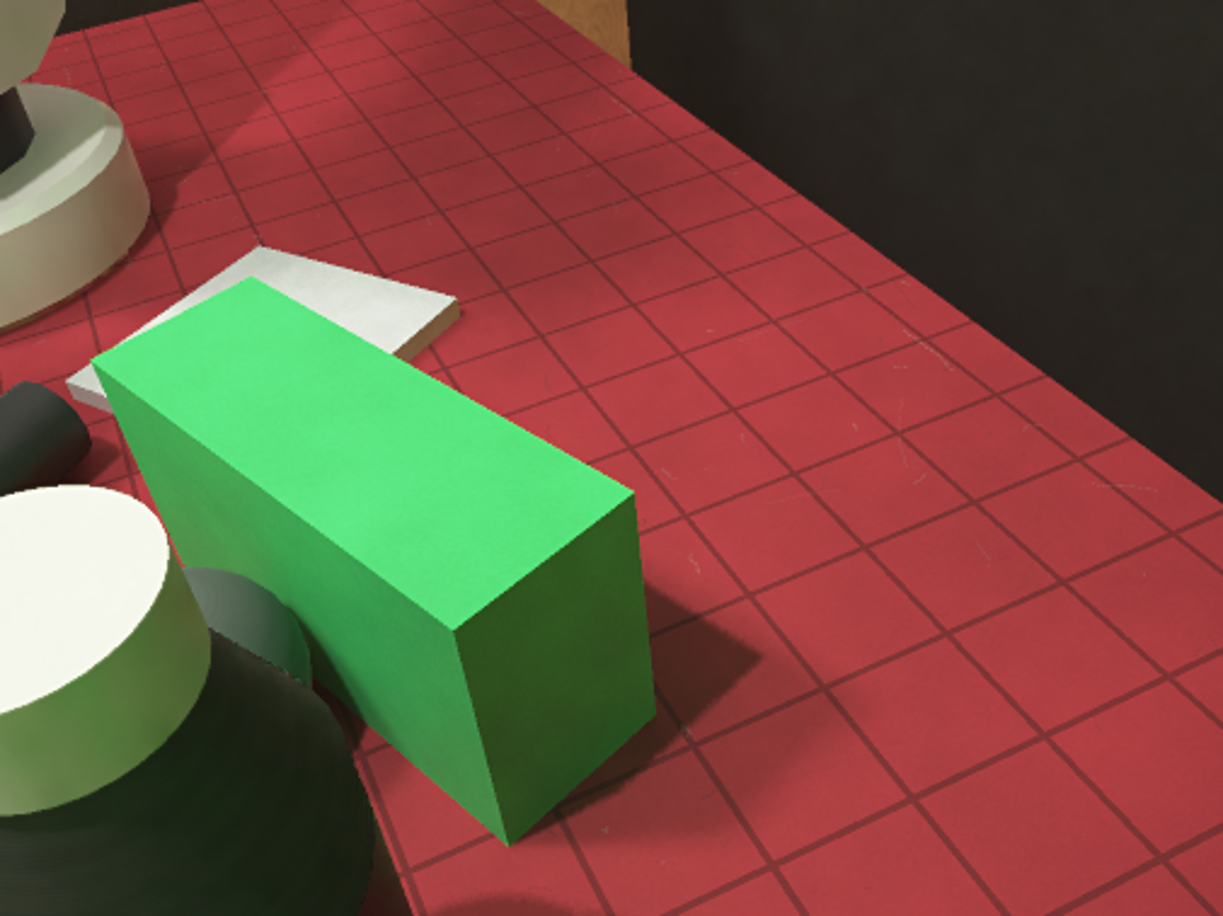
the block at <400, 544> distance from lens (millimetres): 196
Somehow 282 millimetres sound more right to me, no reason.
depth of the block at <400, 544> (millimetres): 196
